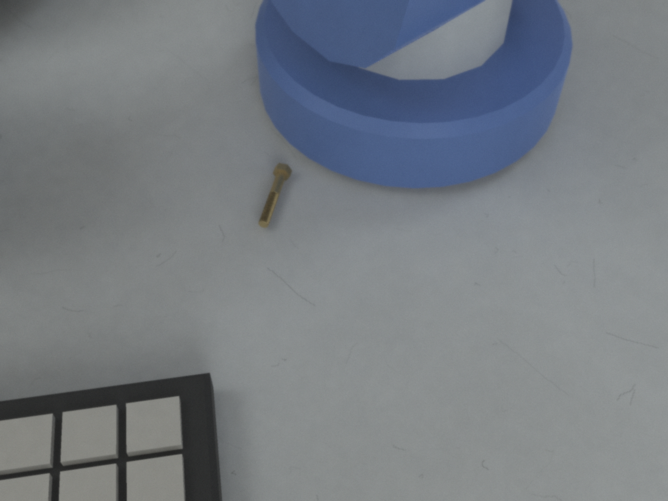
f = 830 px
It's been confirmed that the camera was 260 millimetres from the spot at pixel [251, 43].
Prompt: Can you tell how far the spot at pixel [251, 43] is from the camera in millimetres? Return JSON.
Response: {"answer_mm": 260}

